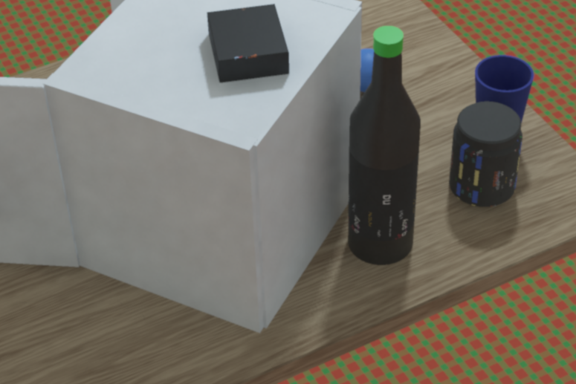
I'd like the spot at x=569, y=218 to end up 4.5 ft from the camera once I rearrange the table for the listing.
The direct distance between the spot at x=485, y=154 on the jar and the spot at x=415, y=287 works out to 0.6 ft.
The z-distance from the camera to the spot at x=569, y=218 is 5.1 ft.
